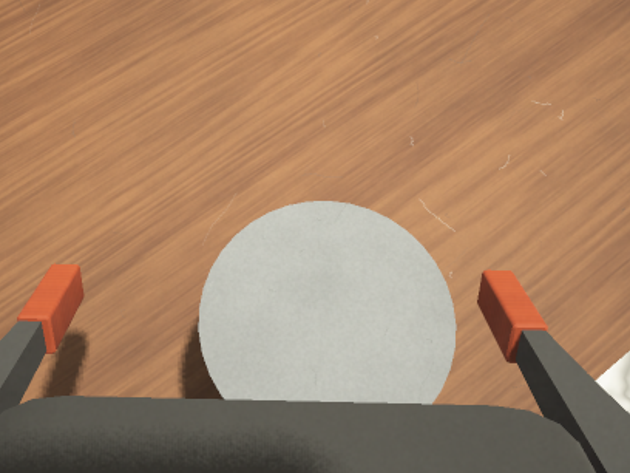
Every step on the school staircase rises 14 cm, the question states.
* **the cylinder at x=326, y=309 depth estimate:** 14.2 cm
